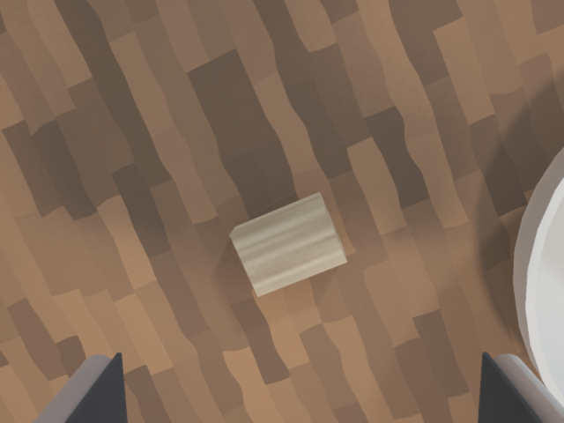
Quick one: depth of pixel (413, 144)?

Somewhere near 21.2cm.

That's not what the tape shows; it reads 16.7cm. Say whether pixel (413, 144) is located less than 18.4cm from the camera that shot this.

Yes

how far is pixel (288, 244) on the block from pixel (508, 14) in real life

It comes to 10.1cm.

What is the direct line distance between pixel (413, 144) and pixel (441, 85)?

2.1cm

